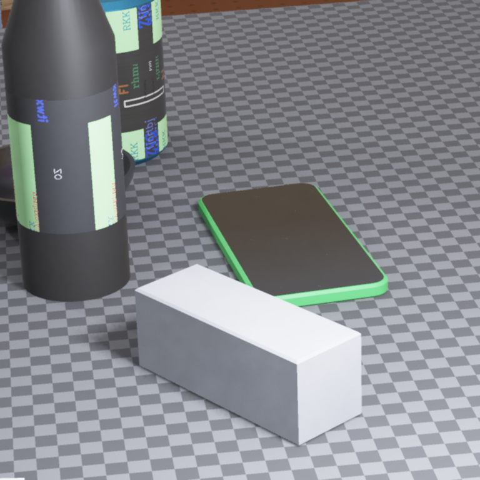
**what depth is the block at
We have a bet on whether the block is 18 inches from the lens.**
31.6 inches

